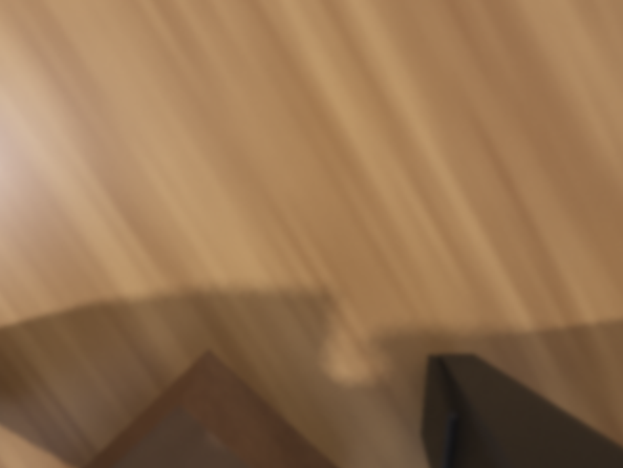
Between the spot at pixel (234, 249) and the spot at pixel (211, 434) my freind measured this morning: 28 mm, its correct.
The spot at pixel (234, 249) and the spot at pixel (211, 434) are 28 mm apart.
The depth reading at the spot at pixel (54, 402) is 95 mm.
